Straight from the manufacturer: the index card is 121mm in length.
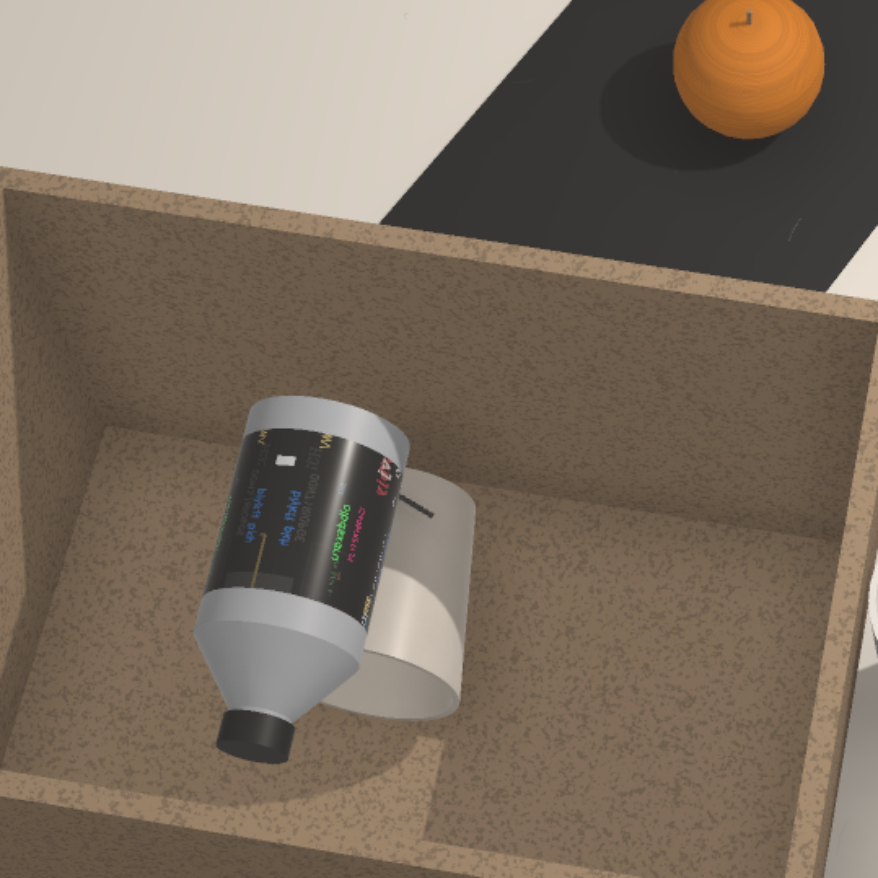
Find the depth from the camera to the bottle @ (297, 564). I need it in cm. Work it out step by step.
True size ≈ 15.1 cm
Opposite edges: (248, 760), (338, 403)
Size in pixels = sqrt((338 - 248)^2 + (760 - 403)^2) = 368 px
Focal length ≈ 2850 px
Depth = focal length * true size / size in pixels = 2850 * 15.1 / 368 = 116.9 cm
